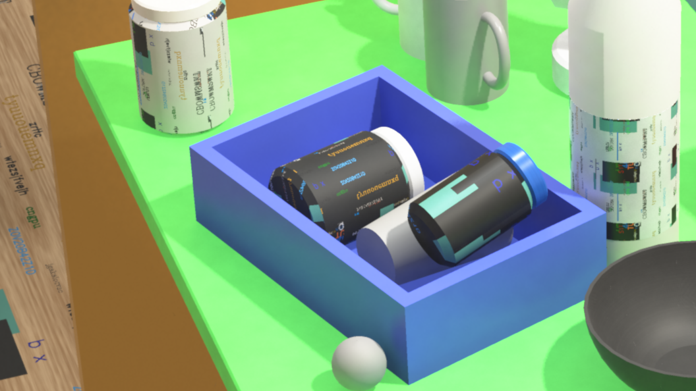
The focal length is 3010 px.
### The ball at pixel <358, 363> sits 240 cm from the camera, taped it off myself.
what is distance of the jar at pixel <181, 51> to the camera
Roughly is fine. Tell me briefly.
It's 271 cm away.

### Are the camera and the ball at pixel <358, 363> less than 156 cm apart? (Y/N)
N.

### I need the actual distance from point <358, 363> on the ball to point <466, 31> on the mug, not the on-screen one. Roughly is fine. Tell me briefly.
45 cm

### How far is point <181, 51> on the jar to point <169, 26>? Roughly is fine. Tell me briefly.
Straight line: 3 cm.

